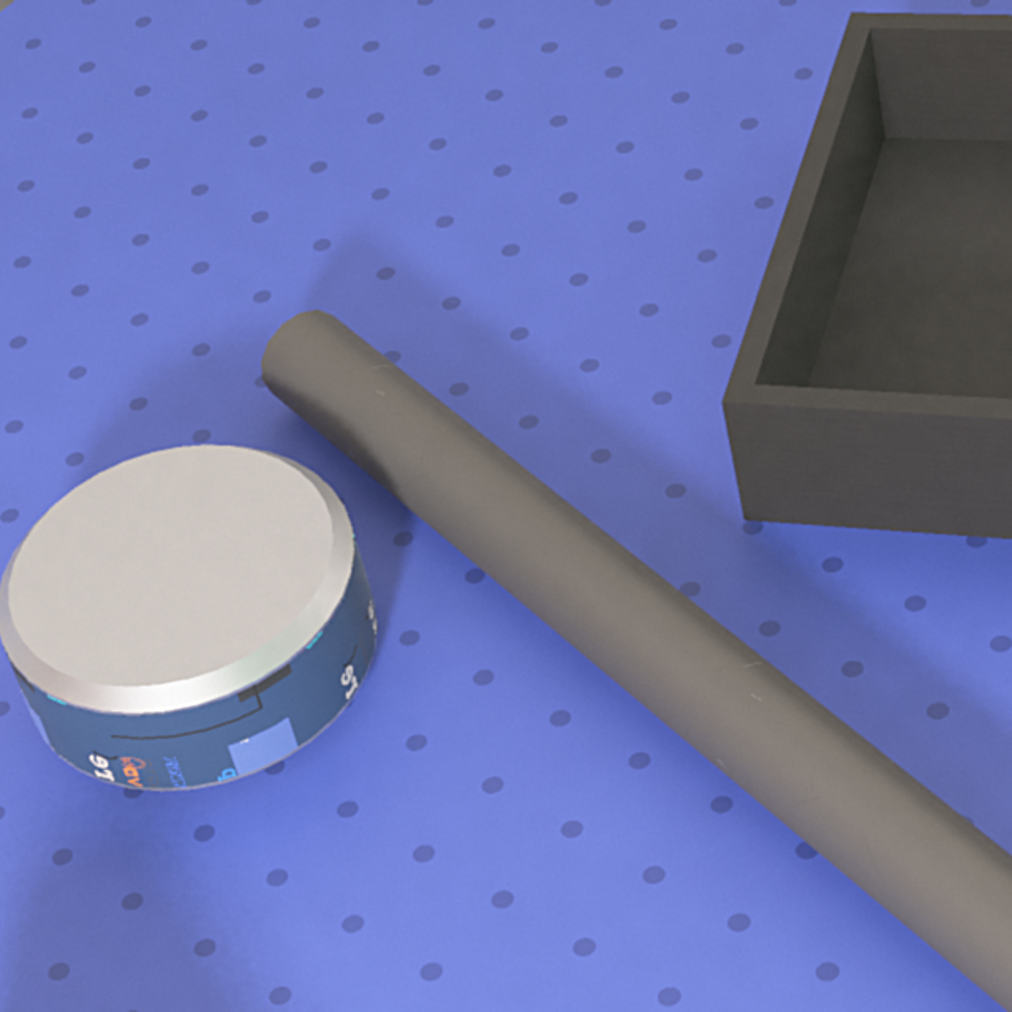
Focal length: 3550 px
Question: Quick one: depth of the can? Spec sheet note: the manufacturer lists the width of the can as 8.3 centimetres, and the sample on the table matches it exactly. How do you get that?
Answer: True size = 8.3 cm (as stated)
Edges: (16, 674), (361, 559)
Size in pixels = sqrt((361 - 16)^2 + (674 - 559)^2) = 364 px
Distance = focal length * true size / size in pixels = 3550 * 8.3 / 364 = 80.9 cm
